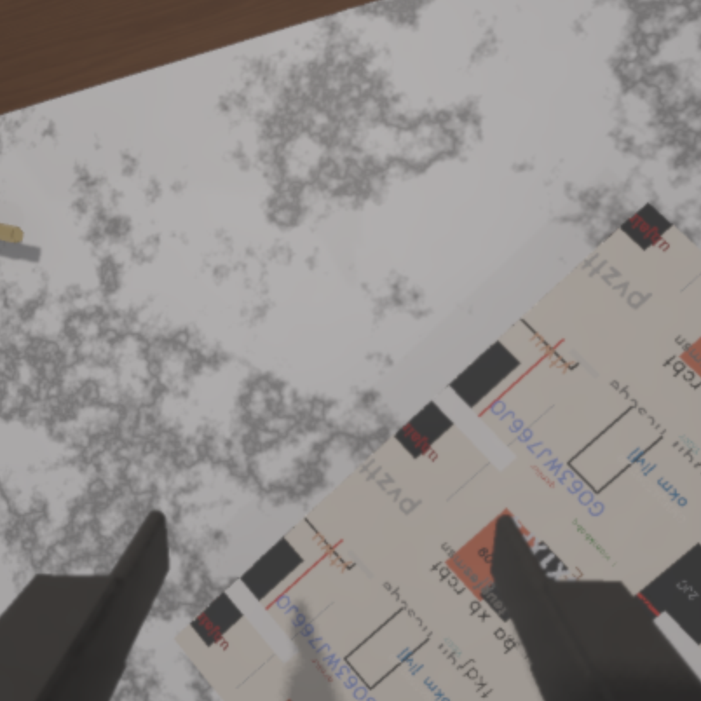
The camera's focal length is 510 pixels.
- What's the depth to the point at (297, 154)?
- It's 22.1 cm away.
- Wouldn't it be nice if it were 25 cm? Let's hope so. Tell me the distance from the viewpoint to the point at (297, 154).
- Roughly 22.1 cm.
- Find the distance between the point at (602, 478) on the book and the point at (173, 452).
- 16.7 cm or so.
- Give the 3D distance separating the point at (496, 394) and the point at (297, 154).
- The distance is about 12.8 cm.
